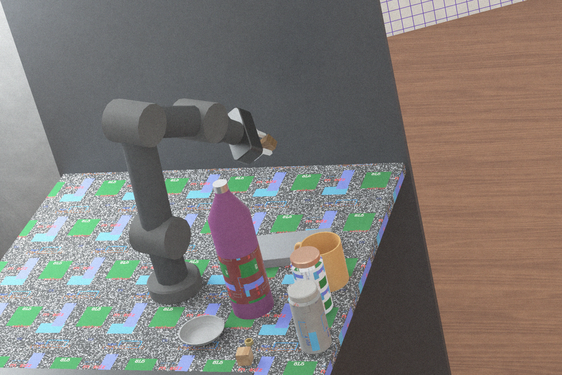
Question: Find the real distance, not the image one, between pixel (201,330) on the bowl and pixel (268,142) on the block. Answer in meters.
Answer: 0.55 m or so.

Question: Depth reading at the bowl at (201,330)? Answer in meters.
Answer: About 2.95 m.

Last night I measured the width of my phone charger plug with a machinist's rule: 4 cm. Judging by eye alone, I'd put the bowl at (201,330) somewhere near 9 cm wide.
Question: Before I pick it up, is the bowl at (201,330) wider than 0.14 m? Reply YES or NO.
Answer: NO.

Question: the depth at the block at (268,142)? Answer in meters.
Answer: Around 3.29 m.

